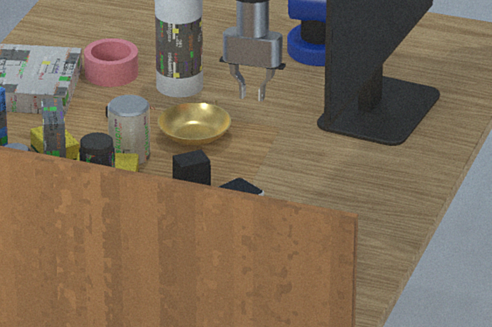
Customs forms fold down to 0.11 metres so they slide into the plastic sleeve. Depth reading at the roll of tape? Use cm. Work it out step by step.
Real size ≈ 10.0 cm
Edge pixels: (84, 62), (137, 62)
Apparent size = 137 − 84 = 53 px
Focal length ≈ 2670 px
Distance = focal length × real size ÷ apparent size = 2670 × 10.0 ÷ 53 = 503.8 cm
